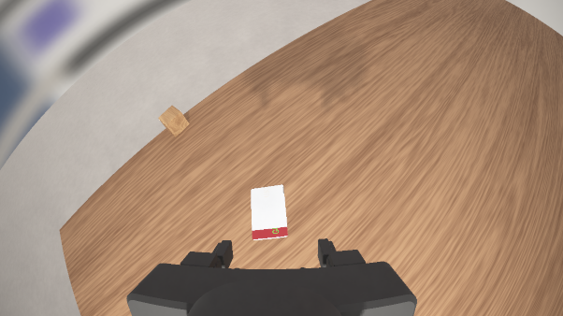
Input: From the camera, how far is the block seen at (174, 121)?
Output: Approximately 473 millimeters
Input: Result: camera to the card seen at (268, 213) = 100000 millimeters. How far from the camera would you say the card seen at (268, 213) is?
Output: I think there's been a mix-up: it looks like 372 millimeters, not 100000 millimeters.
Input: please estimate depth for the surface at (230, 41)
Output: Approximately 2477 millimeters
